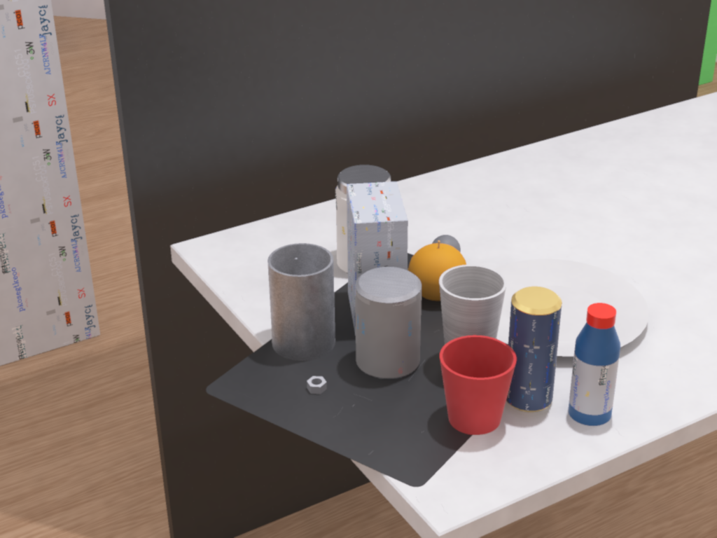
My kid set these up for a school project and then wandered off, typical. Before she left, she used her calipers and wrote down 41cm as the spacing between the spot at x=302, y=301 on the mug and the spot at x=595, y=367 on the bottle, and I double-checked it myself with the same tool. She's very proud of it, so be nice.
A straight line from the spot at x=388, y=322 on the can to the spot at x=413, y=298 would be 5cm long.
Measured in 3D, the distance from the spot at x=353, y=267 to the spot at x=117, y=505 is 121cm.
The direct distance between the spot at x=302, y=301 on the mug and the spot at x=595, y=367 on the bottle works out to 41cm.
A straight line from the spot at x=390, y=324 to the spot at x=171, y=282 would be 70cm long.
